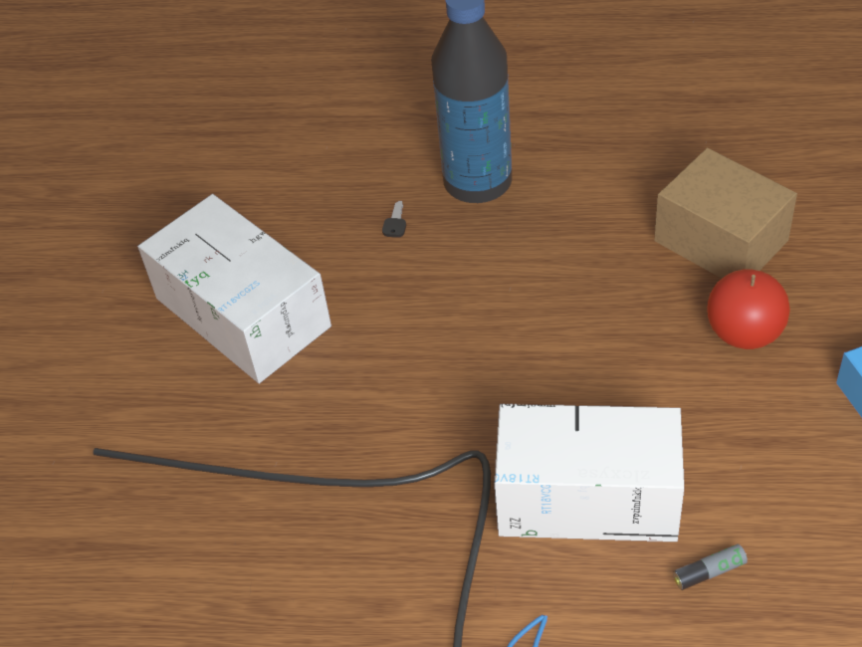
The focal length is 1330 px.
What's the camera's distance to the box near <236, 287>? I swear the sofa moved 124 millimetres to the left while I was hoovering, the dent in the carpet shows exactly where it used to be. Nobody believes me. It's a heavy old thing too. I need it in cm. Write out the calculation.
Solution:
Physical size ≈ 14.8 cm
Edge pixels: (166, 226), (307, 343)
Size in pixels = √((307 - 166)² + (343 - 226)²) = 183 px
Depth = focal length × physical size / size in pixels = 1330 × 14.8 / 183 = 107.6 cm
